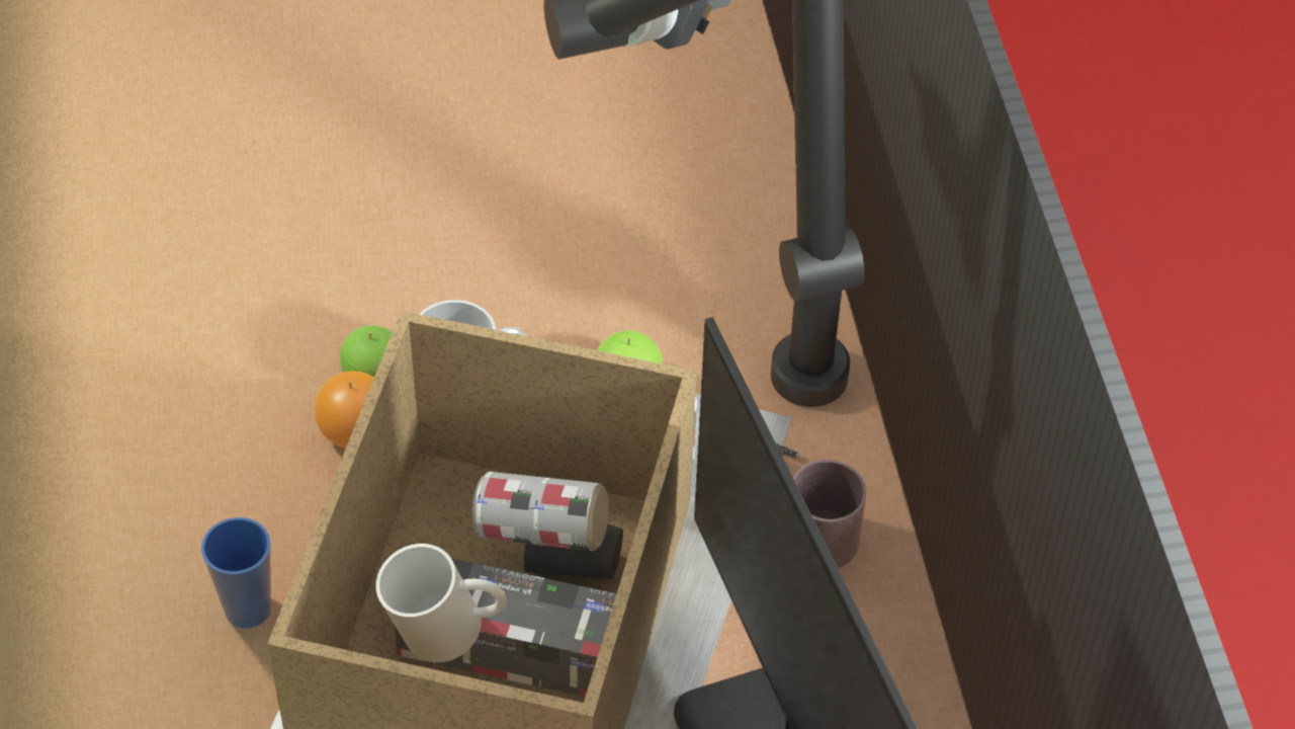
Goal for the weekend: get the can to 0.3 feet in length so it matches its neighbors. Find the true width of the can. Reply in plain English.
About 0.2 feet.
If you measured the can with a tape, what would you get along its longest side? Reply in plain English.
Approximately 0.4 feet.
